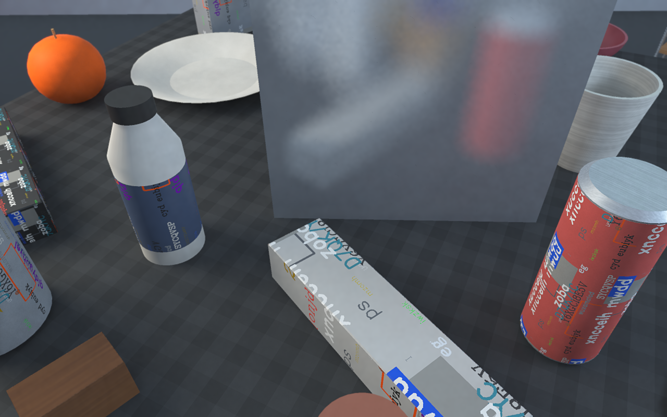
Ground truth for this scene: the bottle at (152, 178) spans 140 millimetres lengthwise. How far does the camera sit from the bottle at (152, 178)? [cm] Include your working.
True size ≈ 14.0 cm, as given
Opposite edges: (120, 87), (185, 261)
Size in the image = √((185 − 120)² + (261 − 87)²) = 186 px
Focal length ≈ 490 px
Distance = focal length × true size ÷ size in the image = 490 × 14.0 ÷ 186 = 36.9 cm
